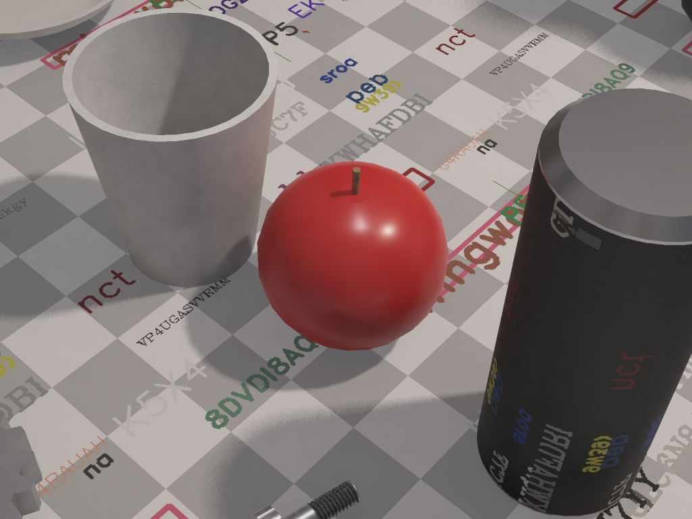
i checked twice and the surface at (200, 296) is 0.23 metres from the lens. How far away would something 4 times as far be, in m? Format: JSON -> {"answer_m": 0.92}
